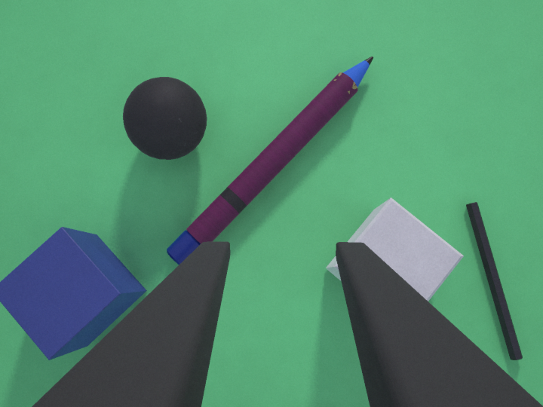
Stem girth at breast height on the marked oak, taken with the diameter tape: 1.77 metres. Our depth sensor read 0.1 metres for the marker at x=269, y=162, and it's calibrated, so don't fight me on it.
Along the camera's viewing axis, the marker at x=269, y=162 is 0.1 metres out.
